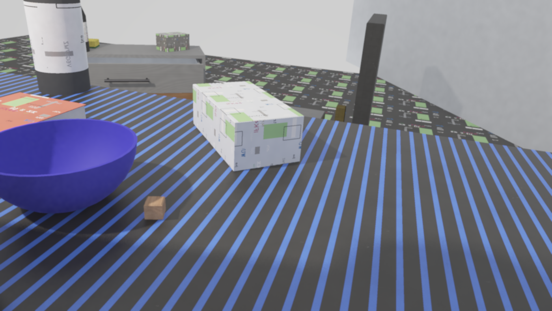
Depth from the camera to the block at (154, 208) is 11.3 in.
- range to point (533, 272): 10.4 in
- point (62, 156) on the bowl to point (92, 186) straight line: 3.6 in
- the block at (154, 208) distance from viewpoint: 11.3 in
